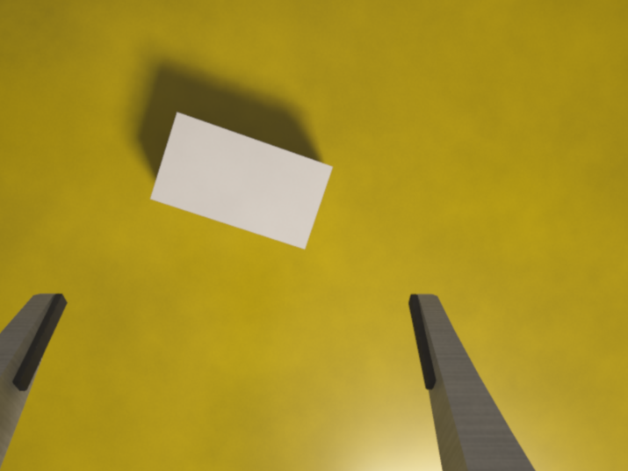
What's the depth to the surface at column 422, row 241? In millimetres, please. I'd say 268 millimetres.
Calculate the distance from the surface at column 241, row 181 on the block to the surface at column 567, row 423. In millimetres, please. I get 251 millimetres.
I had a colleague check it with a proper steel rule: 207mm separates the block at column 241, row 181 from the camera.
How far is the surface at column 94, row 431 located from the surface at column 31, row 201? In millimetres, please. 121 millimetres
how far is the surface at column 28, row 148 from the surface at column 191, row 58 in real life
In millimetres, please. 89 millimetres
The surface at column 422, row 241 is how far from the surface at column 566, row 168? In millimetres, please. Straight line: 88 millimetres.
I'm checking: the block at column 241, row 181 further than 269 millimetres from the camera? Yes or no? no
